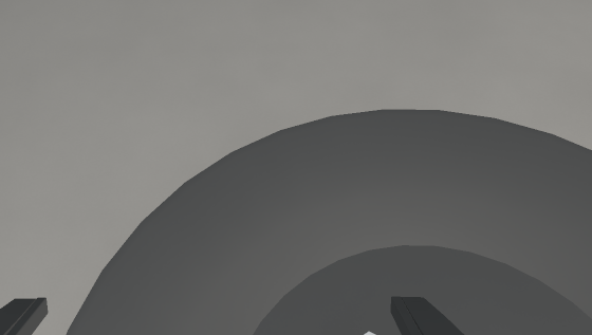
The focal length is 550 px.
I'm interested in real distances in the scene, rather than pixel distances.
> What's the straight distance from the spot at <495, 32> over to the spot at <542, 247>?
12 centimetres
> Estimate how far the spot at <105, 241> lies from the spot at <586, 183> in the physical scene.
18.5 centimetres
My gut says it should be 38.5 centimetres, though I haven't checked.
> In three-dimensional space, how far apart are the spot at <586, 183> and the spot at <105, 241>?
18.5 centimetres
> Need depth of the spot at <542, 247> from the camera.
20.9 centimetres
